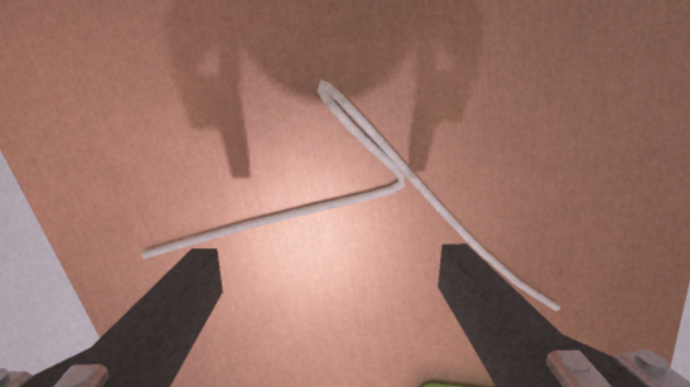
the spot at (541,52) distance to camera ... 6.3 inches
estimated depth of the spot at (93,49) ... 5.6 inches
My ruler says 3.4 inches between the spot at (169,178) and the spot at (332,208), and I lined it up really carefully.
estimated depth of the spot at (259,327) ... 7.6 inches
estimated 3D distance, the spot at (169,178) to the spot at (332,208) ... 3.4 inches
